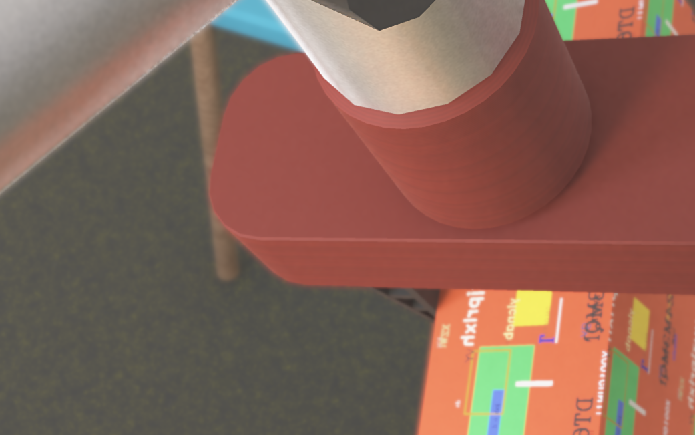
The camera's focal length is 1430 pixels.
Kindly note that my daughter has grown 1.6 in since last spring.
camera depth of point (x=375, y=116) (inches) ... 11.2
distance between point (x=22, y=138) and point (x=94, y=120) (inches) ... 73.8
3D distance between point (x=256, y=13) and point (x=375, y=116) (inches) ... 46.5
